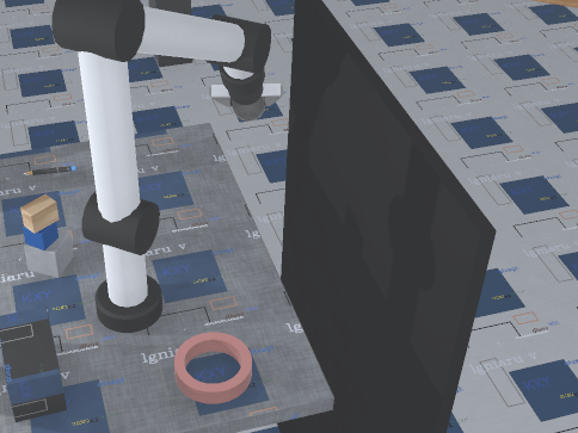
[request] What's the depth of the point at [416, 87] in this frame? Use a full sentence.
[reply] The distance from the camera to the point at [416, 87] is 139.2 inches.
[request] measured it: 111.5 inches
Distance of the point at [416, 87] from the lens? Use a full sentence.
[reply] In camera coordinates, the point at [416, 87] has a depth of 111.5 inches.
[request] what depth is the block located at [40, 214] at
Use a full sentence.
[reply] Relative to the camera, the block located at [40, 214] sits at a depth of 40.2 inches.
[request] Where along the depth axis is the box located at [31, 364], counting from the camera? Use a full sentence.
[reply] The range from the camera to the box located at [31, 364] is 35.2 inches.
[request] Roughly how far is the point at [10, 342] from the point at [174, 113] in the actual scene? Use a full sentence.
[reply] In the real scene, the point at [10, 342] and the point at [174, 113] are separated by 71.2 inches, point to point.
